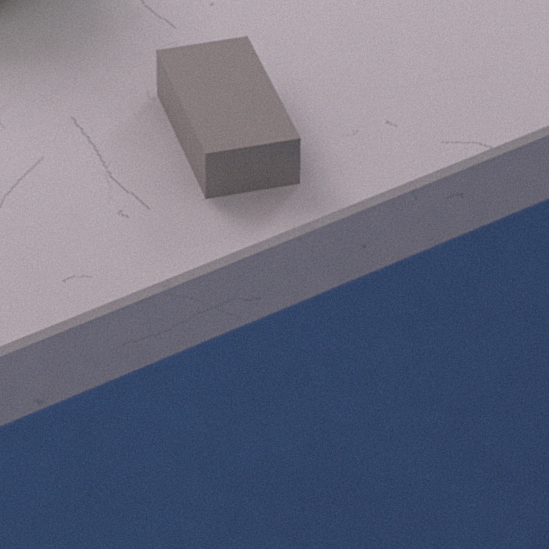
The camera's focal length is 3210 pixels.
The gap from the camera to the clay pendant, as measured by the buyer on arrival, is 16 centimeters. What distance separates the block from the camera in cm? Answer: 101 centimeters.
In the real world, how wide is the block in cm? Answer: 3.5 centimeters.
